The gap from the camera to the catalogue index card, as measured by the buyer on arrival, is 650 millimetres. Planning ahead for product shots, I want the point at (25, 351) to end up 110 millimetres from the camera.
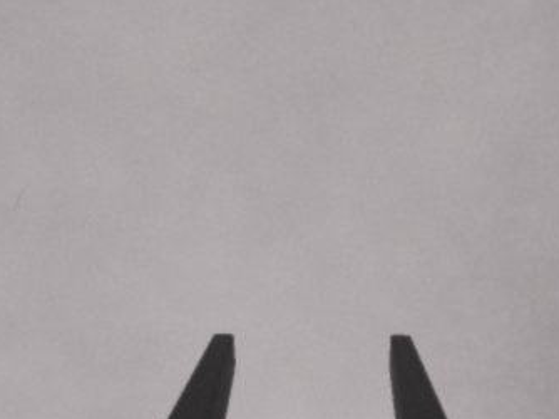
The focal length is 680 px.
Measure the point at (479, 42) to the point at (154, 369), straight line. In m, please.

0.114 m.

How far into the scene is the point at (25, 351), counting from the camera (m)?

0.181 m.

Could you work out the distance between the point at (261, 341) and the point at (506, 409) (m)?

0.066 m.

